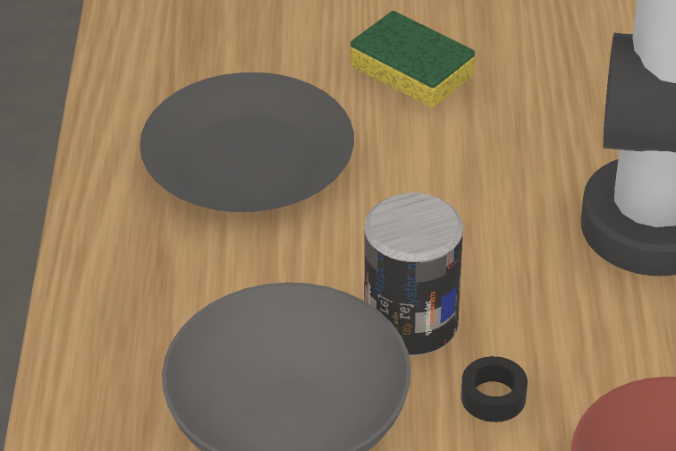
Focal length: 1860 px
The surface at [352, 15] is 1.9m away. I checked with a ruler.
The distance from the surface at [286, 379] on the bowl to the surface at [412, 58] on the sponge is 0.4m.
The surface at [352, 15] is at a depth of 1.9m.
